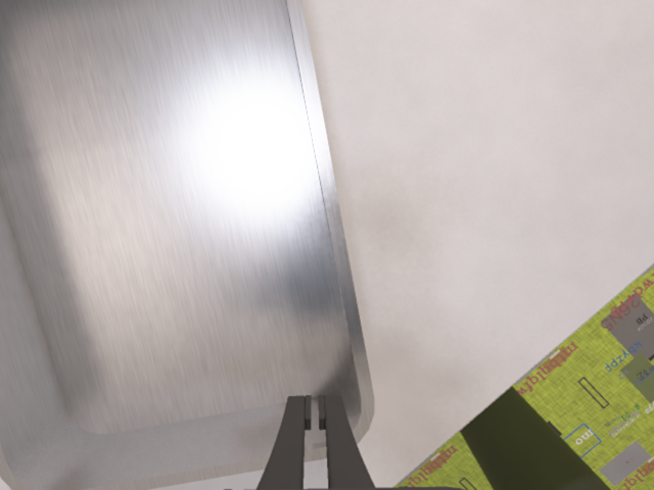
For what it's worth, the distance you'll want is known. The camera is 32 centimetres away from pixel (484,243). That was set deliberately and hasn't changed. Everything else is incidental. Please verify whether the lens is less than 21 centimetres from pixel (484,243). no
